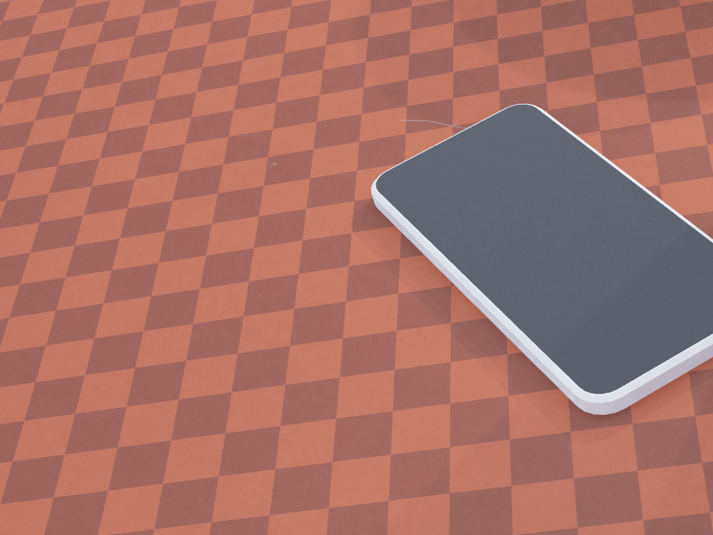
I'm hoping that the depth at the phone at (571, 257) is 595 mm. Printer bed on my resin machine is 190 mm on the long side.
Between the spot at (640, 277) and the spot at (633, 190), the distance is 43 mm.
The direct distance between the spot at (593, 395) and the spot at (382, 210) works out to 127 mm.
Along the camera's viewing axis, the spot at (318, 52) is 647 mm out.
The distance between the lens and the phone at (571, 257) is 502 mm.
